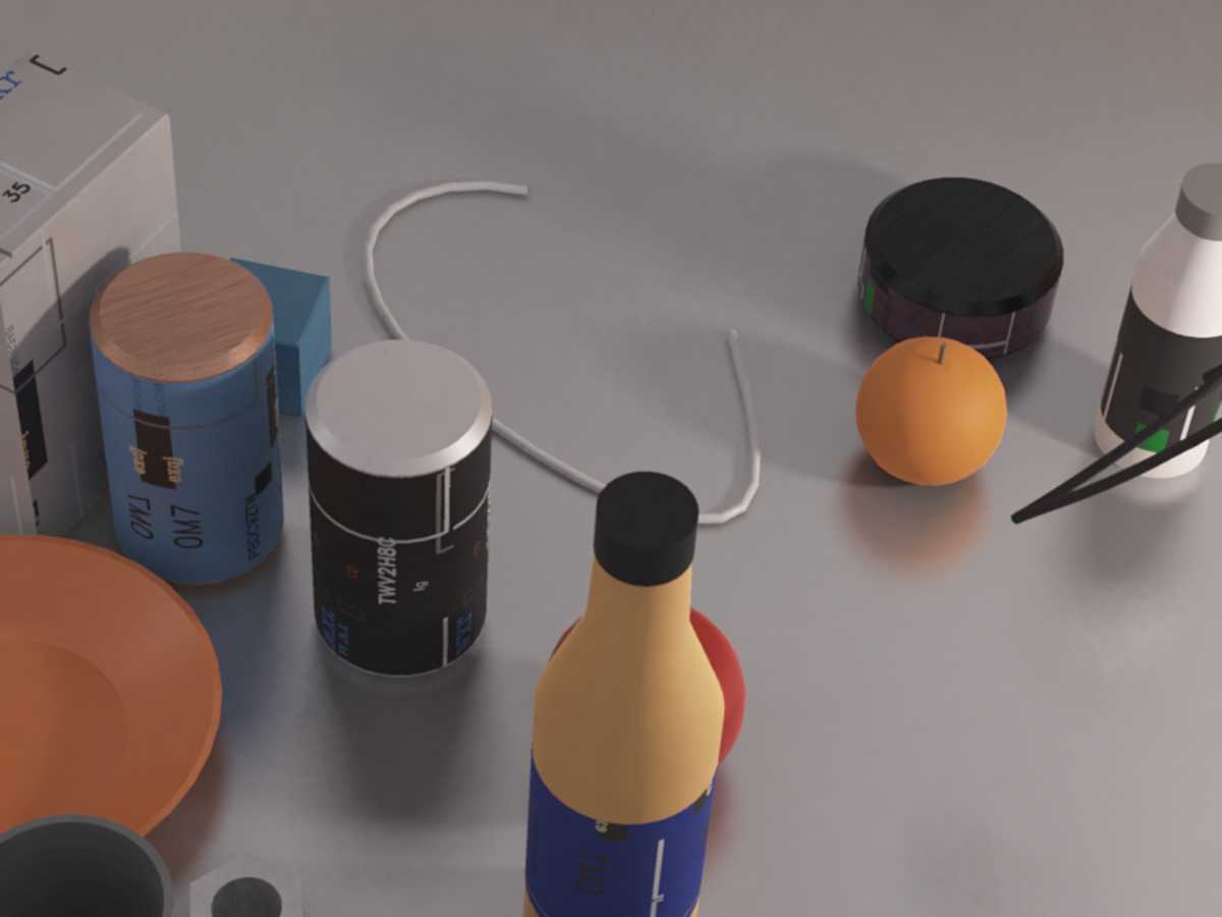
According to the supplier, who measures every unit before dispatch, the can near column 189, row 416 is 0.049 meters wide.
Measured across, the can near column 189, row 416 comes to 0.049 meters.
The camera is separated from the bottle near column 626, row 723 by 0.638 meters.
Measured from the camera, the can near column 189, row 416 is 0.754 meters away.
